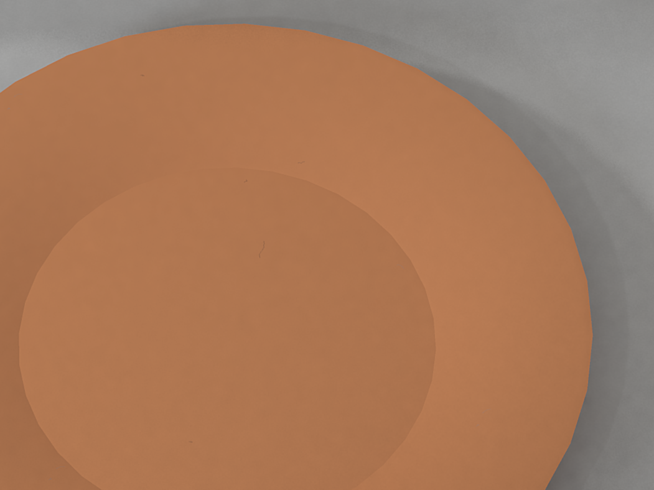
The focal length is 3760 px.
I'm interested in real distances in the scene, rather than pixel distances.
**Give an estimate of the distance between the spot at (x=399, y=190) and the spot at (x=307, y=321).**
6 cm

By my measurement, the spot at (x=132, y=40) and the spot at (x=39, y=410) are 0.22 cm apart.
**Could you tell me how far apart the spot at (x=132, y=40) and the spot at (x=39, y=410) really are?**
Roughly 15 cm. The 0.22 cm figure must have the wrong number or unit.

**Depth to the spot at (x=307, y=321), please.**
129 cm

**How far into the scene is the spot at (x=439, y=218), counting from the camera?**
130 cm

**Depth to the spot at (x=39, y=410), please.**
127 cm

